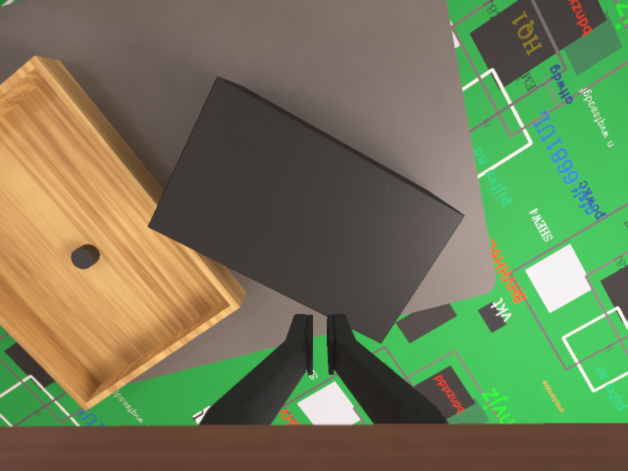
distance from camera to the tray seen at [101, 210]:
0.37 m
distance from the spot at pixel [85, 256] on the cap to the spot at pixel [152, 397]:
0.15 m
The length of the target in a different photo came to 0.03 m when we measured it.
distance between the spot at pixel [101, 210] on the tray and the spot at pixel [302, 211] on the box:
0.19 m
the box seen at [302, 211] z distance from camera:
0.28 m
